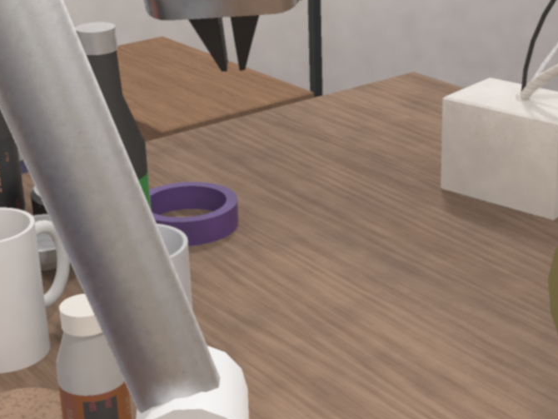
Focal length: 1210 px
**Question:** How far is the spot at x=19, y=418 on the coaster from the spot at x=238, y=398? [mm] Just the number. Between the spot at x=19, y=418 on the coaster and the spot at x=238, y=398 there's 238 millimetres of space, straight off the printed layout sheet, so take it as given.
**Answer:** 238

